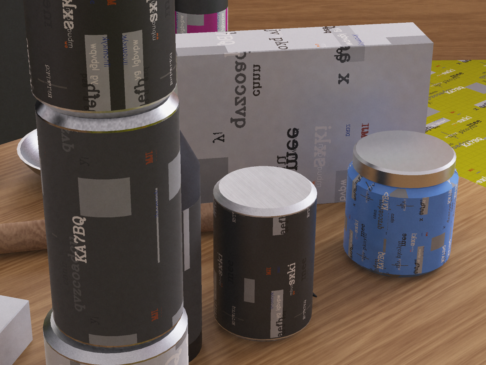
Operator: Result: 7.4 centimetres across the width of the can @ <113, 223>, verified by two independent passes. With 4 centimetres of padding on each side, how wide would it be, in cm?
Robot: 15.4 centimetres
